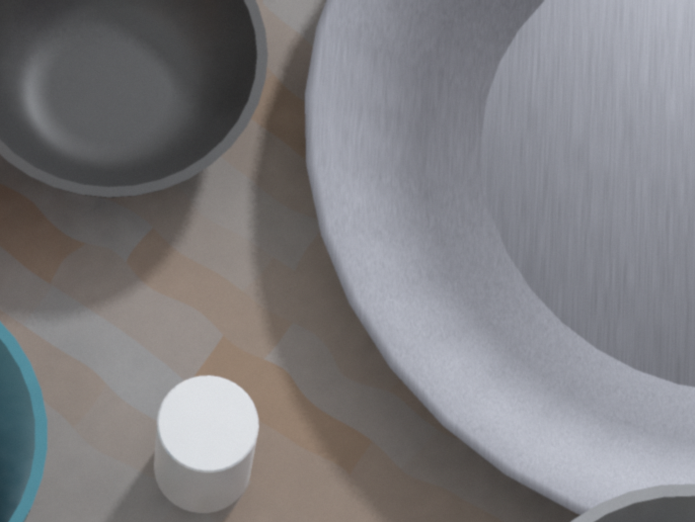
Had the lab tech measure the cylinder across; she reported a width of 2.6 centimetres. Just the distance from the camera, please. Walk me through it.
Actual span ≈ 2.6 cm (as stated)
Edge pixels: (156, 436), (253, 452)
Span in pixels = √((253 − 156)² + (452 − 436)²) = 98 px
Focal length ≈ 2840 px
Depth = focal length × actual span ÷ span in pixels = 2840 × 2.6 ÷ 98 = 75.3 cm
